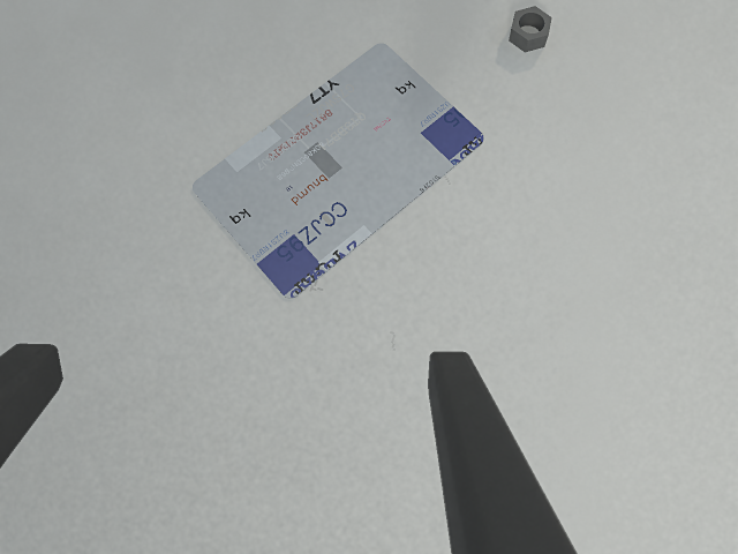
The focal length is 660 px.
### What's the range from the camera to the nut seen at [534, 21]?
23.5 centimetres

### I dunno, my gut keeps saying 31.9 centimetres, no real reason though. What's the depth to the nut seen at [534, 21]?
23.5 centimetres

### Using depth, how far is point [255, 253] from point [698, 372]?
13.9 centimetres

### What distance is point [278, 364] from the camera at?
20.2 centimetres

